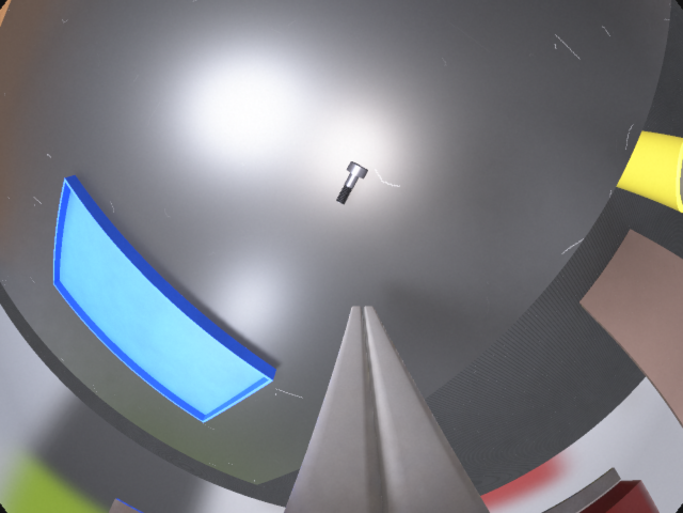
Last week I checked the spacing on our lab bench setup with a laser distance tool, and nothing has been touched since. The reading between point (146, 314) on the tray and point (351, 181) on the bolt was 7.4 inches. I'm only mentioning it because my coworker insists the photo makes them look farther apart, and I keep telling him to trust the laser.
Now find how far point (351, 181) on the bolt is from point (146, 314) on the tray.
I get 7.4 inches.

